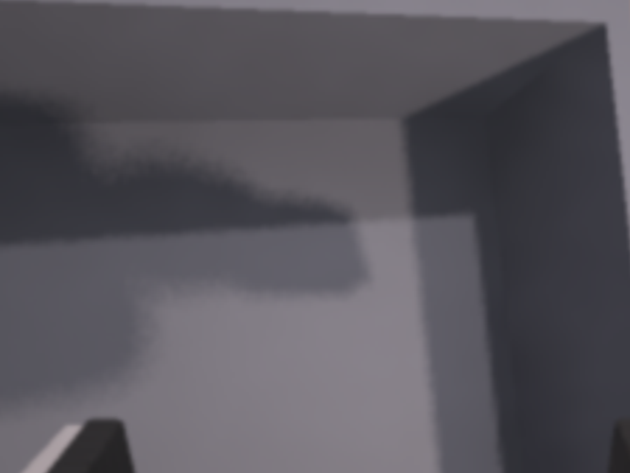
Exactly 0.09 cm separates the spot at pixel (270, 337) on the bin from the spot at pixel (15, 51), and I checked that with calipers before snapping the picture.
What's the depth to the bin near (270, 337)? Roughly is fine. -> 0.18 m
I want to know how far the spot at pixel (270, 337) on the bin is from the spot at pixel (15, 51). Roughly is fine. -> That 0.09 cm doesn't fit this picture. I'd estimate 0.09 m.
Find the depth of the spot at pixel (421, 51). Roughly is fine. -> 0.14 m
